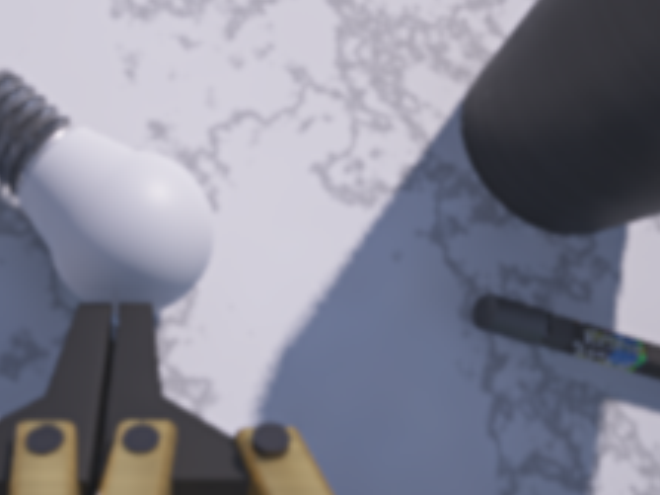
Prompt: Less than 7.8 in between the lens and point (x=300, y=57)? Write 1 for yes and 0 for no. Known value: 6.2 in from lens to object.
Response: 1

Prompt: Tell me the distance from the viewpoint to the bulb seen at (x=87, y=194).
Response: It's 4 in away.

